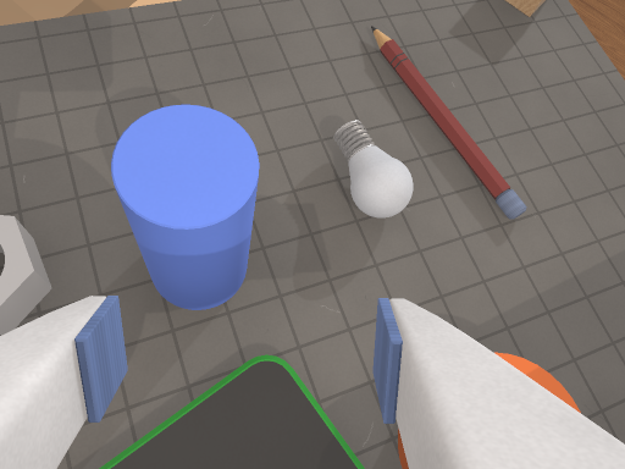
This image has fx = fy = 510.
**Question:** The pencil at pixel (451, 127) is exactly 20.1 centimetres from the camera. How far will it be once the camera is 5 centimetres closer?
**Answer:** 15.1 centimetres

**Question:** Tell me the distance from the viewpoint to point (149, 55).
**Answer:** ~20 centimetres

